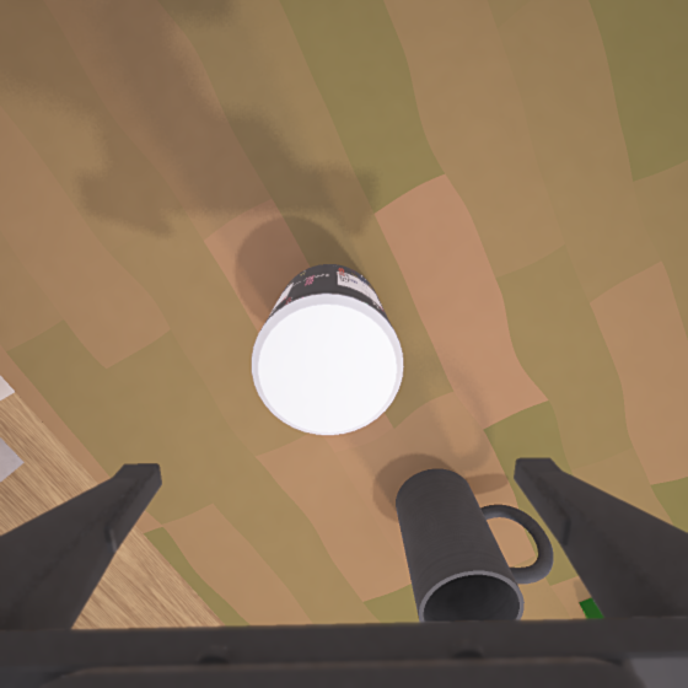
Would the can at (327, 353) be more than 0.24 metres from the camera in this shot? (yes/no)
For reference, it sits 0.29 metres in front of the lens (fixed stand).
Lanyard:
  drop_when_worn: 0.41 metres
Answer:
Yes.
